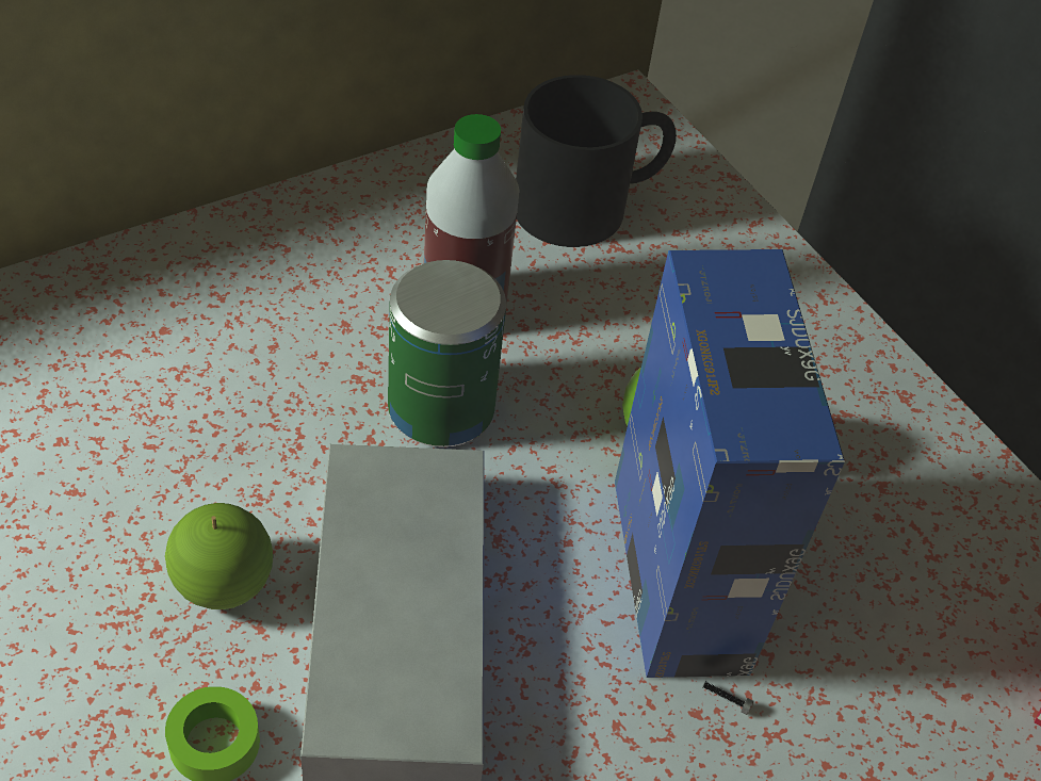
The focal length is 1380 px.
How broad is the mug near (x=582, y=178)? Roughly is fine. 0.1 m
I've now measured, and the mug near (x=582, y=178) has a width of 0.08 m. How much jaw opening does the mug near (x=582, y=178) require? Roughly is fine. 0.08 m
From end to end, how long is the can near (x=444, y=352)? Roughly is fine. 0.1 m
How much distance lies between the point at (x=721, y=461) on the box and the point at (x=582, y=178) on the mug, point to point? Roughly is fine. 0.33 m
